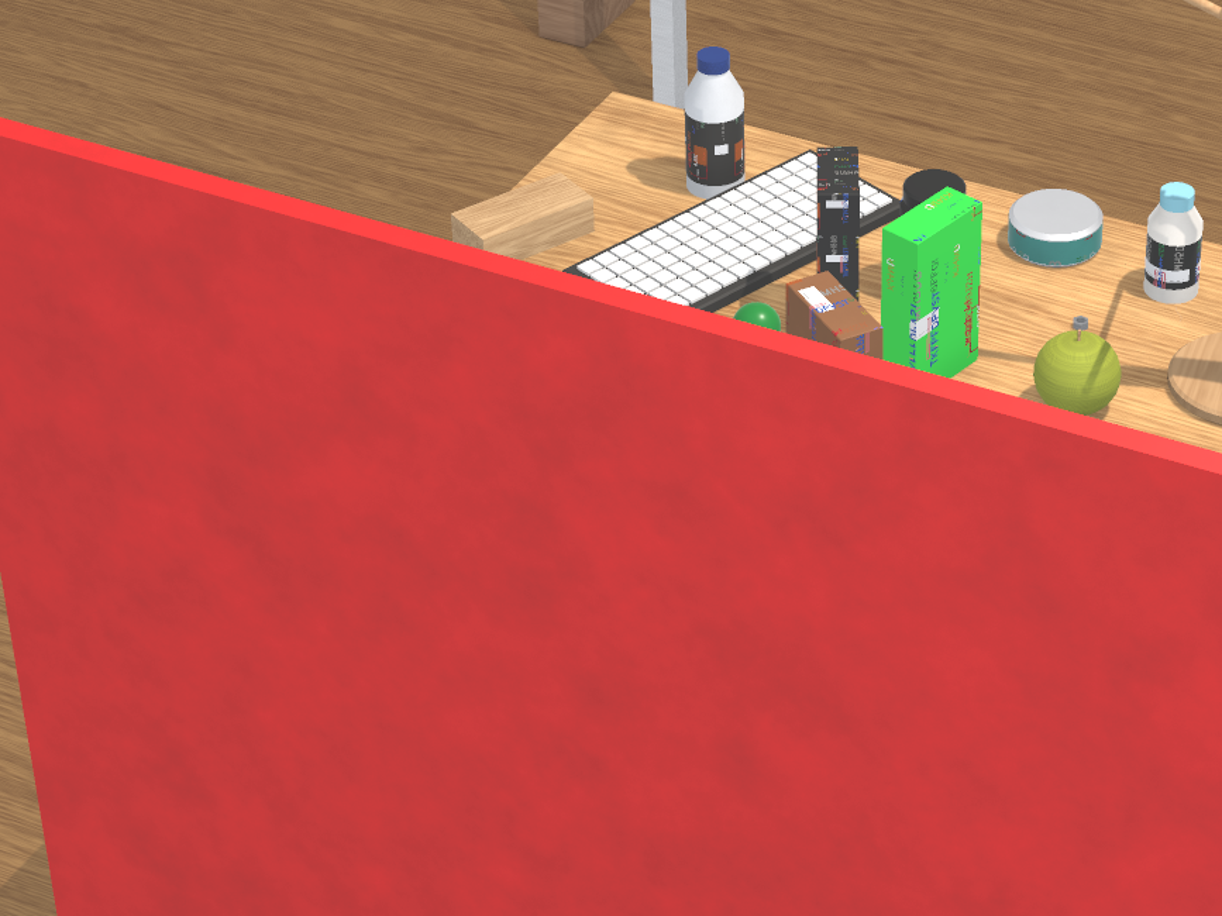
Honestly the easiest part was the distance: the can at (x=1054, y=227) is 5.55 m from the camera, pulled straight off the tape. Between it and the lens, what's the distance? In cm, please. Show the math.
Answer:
Distance: about 555.0 cm (from the question)
So the depth is 555.0 cm.
